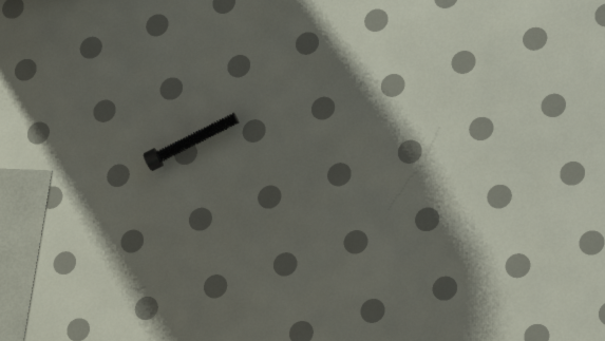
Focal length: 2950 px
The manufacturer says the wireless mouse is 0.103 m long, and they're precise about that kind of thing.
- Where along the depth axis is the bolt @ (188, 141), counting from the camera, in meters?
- 0.89 m
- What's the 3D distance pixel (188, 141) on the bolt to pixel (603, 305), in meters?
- 0.138 m
